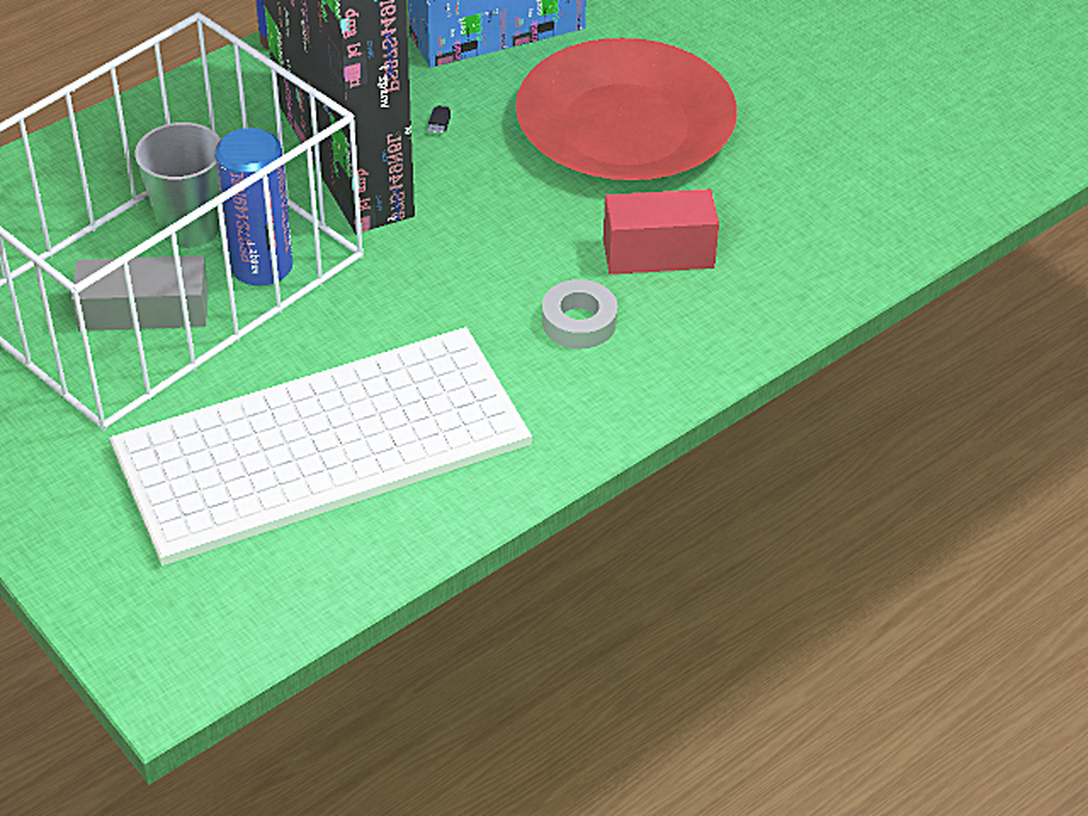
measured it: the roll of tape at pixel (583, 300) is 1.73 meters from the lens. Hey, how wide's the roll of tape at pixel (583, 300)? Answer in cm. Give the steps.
Depth: about 173.0 cm (as stated)
Opposite edges: (543, 313), (616, 313)
Apparent span = 616 - 543 = 73 px
Focal length: about 2110 px
Real span = depth * apparent span / focal length = 173.0 * 73 / 2110 = 6.0 cm
